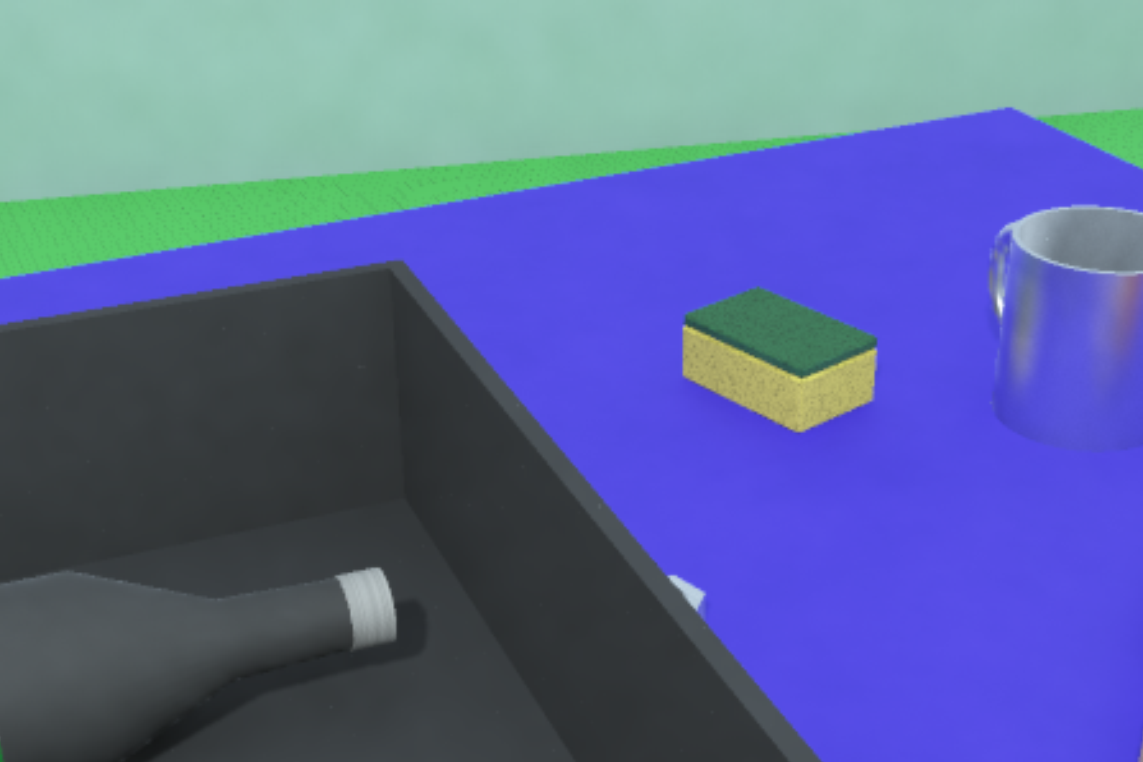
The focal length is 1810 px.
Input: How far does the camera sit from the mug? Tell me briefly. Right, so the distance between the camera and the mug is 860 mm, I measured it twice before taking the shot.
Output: It's 860 mm, as stated.
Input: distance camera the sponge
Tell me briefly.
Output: Depth: 903 mm.
